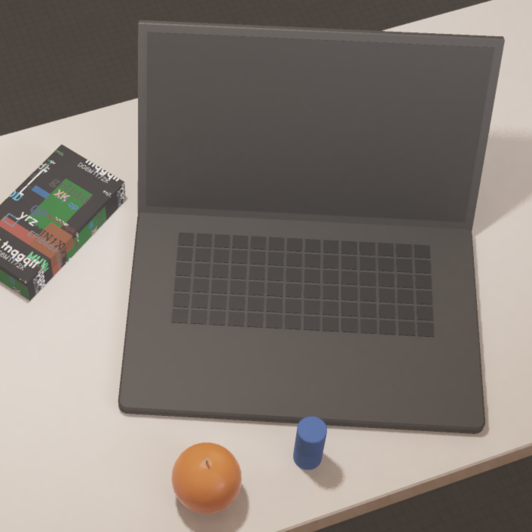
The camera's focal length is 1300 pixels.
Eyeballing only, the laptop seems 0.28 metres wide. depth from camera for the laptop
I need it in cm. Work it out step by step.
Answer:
Actual span ~ 35.4 cm
Endpoints: (137, 217), (472, 234)
Span in the image = sqrt((472 - 137)**2 + (234 - 217)**2) = 335 px
Distance = focal length * actual span / span in the image = 1300 * 35.4 / 335 = 137.4 cm
